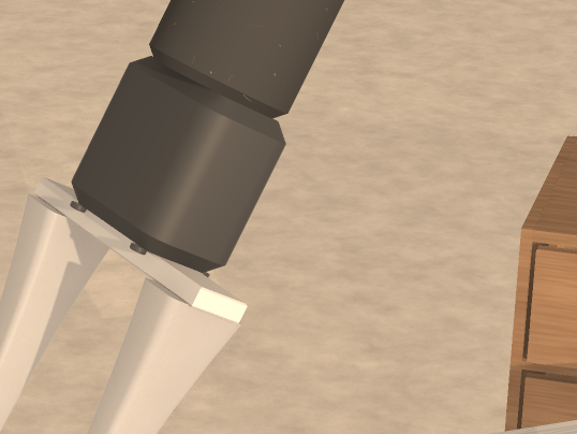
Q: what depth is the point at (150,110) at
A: 583 mm
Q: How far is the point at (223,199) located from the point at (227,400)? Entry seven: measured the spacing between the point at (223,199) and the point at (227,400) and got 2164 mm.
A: 2164 mm
